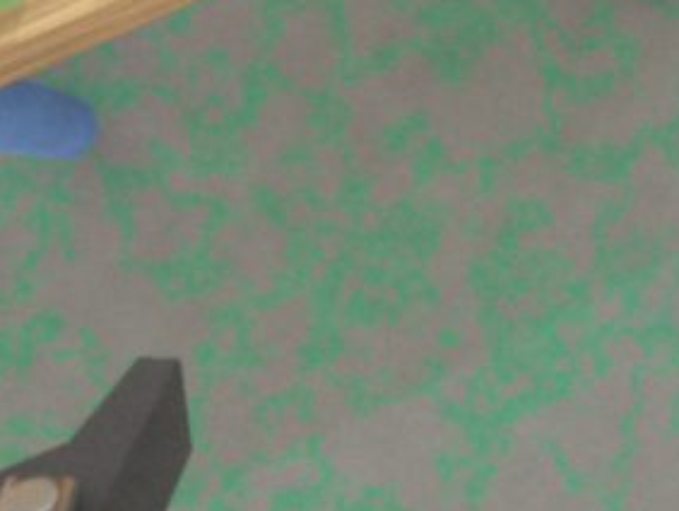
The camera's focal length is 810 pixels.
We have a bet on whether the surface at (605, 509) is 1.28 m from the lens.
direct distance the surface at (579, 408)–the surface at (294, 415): 0.4 m.
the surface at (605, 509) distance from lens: 1.14 m.
